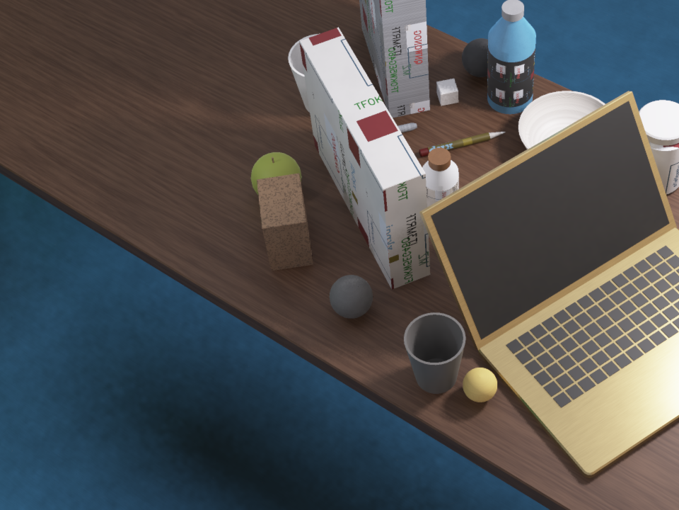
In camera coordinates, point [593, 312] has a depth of 168 centimeters.
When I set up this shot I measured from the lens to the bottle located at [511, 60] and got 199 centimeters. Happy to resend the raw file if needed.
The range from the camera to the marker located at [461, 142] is 205 centimeters.
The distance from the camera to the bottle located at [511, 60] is 199 centimeters.
